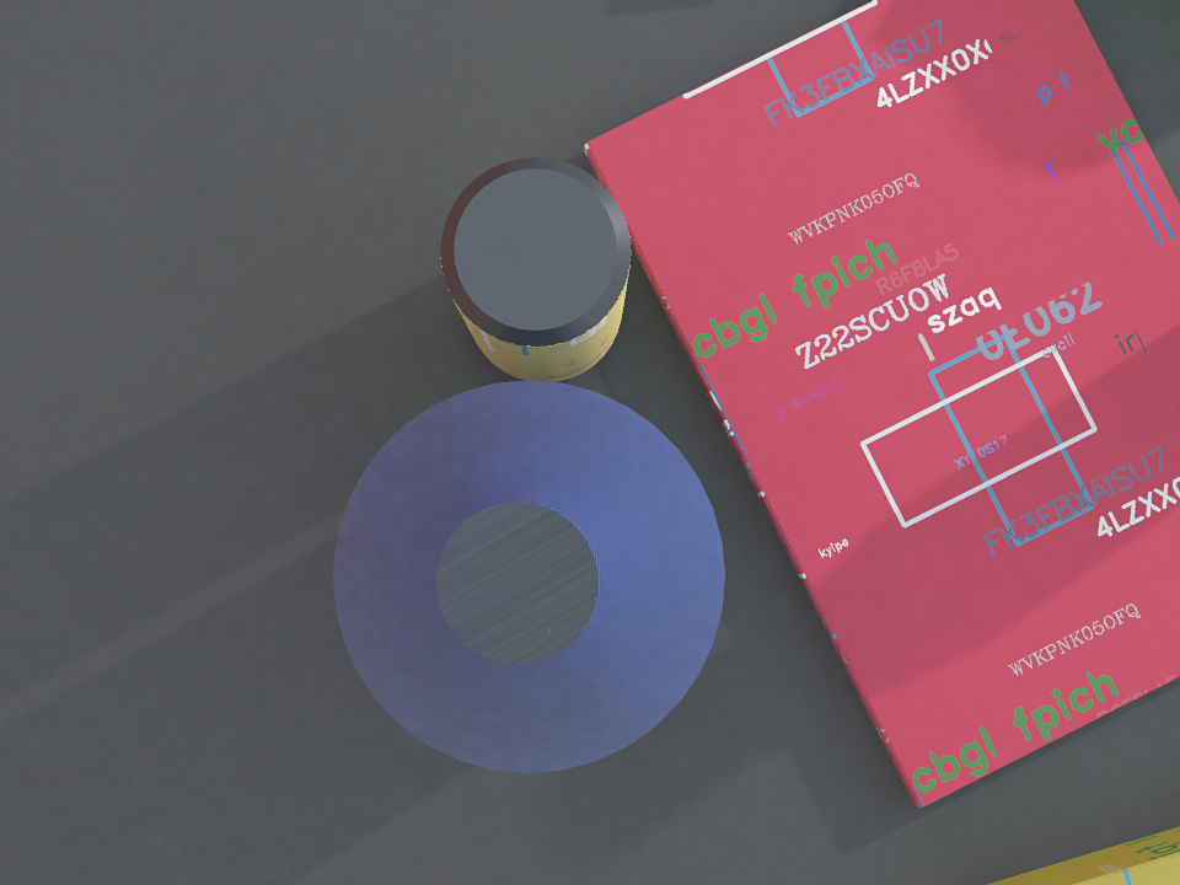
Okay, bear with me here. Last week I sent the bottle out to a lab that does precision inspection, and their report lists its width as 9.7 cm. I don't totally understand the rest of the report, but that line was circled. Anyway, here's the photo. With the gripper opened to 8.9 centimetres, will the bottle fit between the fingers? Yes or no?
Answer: no
